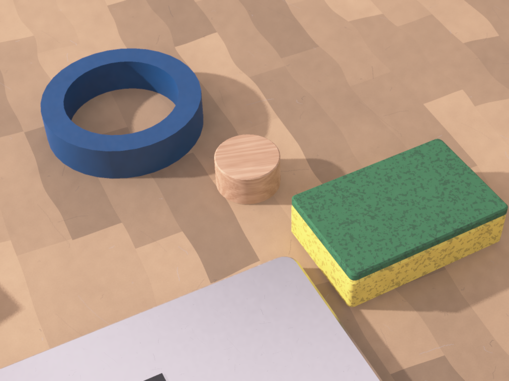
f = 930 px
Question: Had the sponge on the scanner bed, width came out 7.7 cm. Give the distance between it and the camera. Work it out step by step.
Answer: Real size = 7.7 cm, as given
Edge pixels: (374, 163), (425, 274)
Size in the image = √((425 − 374)² + (274 − 163)²) = 122 px
Depth = focal length × real size / size in the image = 930 × 7.7 / 122 = 58.7 cm
